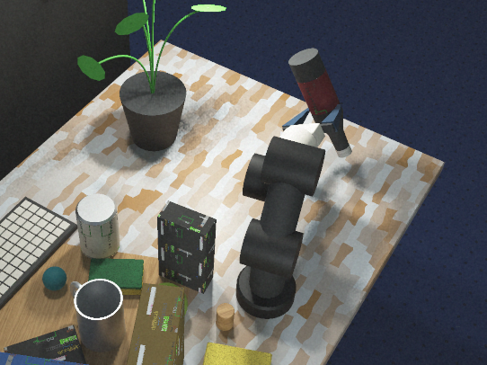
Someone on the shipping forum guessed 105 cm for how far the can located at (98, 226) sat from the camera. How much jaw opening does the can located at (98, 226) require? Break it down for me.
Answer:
Distance ~ 138.7 cm
Edges: (78, 228), (118, 224)
Span in the image = sqrt((118 - 78)**2 + (228 - 224)**2) = 40 px
Focal length ~ 780 px
Actual span = distance * span in the image / focal length = 138.7 * 40 / 780 = 7.1 cm
